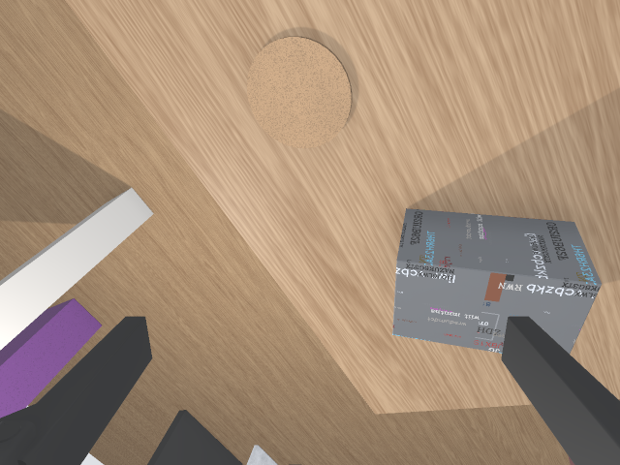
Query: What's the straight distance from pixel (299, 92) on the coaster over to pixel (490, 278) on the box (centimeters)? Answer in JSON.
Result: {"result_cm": 23.3}
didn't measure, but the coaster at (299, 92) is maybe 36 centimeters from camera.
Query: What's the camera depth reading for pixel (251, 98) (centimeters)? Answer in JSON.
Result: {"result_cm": 38}
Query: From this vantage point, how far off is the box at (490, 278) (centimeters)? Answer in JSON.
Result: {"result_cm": 32}
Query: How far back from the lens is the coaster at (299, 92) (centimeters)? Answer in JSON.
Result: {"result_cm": 36.3}
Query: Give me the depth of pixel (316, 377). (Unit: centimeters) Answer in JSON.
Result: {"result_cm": 215.3}
